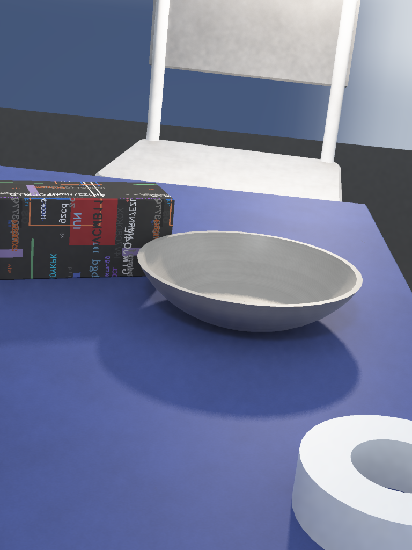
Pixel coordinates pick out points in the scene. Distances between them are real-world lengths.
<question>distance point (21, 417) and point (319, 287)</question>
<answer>19.4 centimeters</answer>
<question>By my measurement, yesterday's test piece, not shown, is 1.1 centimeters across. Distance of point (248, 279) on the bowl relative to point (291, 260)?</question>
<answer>2.7 centimeters</answer>
